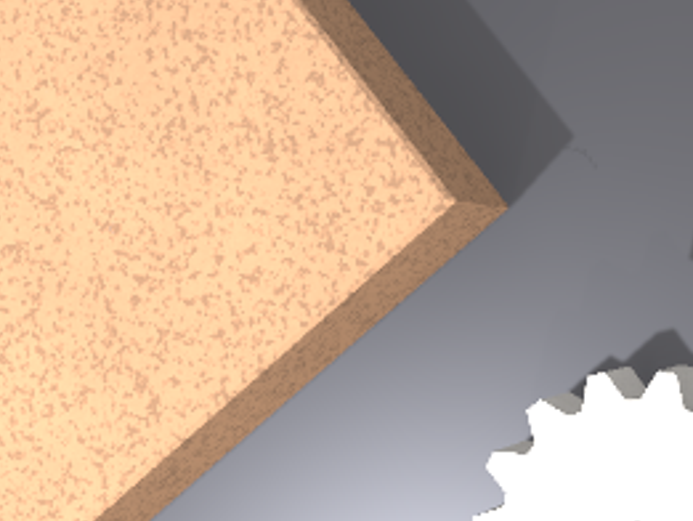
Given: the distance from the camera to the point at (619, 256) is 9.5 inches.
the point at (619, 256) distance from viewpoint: 9.5 inches
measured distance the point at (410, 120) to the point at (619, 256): 1.5 inches
